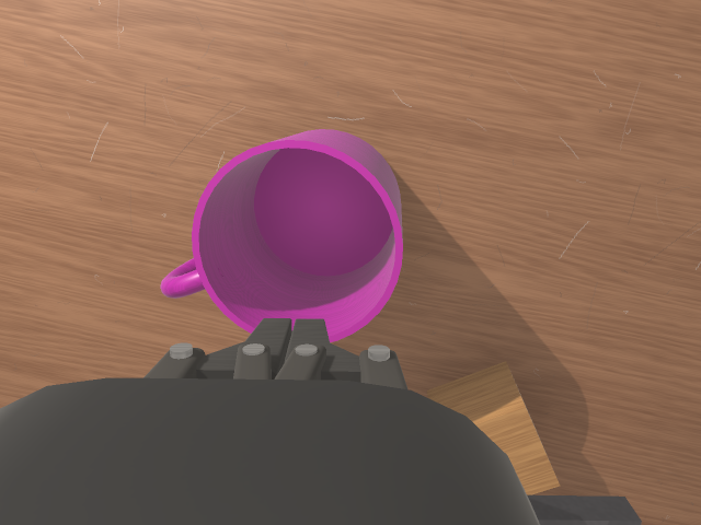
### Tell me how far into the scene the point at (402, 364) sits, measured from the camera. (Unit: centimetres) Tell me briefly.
The camera is 33.2 cm from the point at (402, 364).

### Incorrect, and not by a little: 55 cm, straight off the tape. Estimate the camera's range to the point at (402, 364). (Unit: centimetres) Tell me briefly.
It's 55 cm away.

